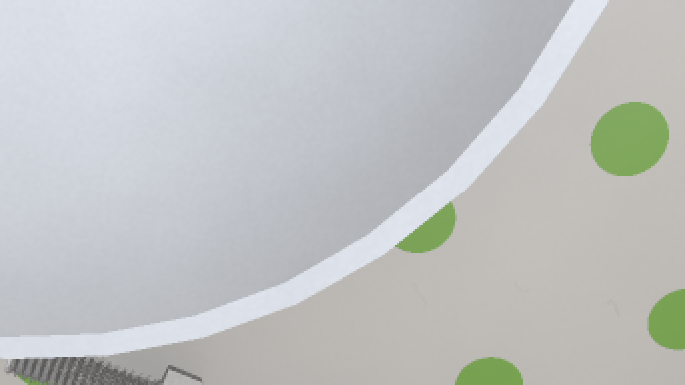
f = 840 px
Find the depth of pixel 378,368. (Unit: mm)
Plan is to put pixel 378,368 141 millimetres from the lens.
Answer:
approx. 137 millimetres
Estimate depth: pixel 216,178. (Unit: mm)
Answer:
approx. 106 millimetres
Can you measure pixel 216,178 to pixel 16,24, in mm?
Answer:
approx. 35 millimetres
